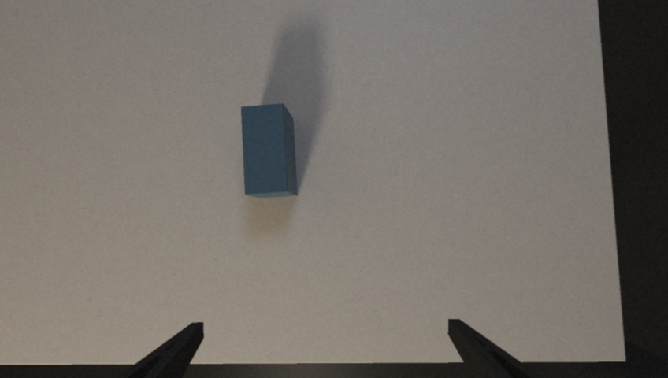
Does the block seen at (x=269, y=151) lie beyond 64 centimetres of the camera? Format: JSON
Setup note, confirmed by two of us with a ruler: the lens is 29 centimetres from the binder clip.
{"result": false}
